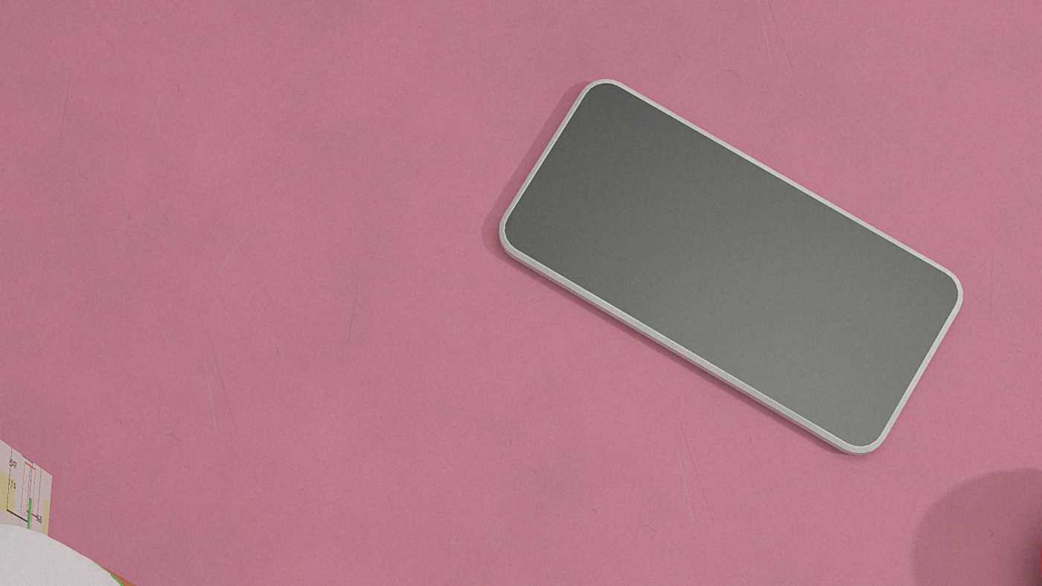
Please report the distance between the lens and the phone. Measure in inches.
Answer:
30.1 in
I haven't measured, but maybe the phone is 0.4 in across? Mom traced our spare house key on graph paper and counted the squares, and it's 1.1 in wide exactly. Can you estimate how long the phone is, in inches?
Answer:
6 in
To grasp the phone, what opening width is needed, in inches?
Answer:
2.9 in
